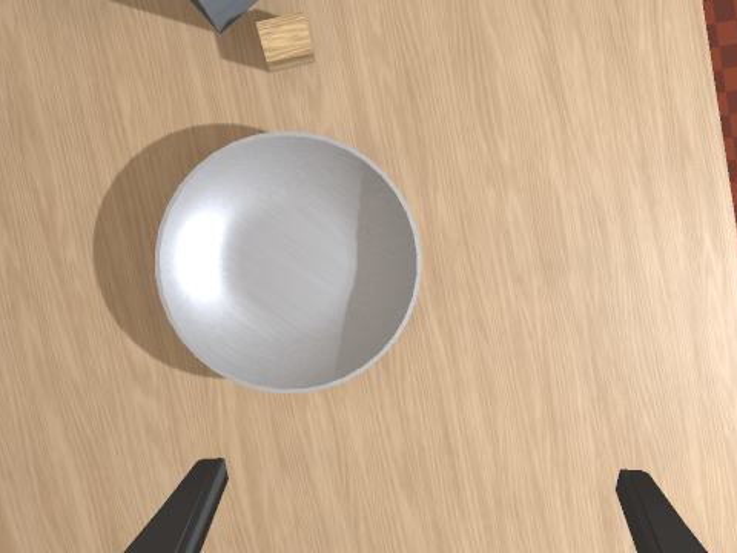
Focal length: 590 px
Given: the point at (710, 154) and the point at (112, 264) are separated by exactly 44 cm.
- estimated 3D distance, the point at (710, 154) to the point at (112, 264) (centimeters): 44
